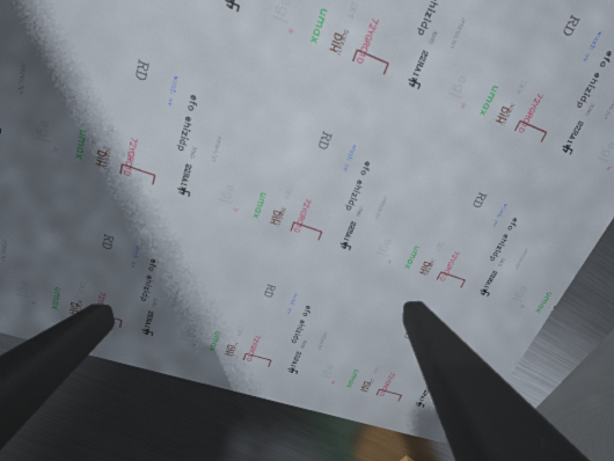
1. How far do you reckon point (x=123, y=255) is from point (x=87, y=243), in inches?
0.6 in.
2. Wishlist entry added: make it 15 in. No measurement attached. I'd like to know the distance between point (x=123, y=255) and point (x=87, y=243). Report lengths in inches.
0.6 in.
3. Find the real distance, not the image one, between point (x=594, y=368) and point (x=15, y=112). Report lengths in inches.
58.7 in.
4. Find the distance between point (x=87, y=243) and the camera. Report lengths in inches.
5.6 in.
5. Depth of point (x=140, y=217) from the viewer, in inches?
5.4 in.
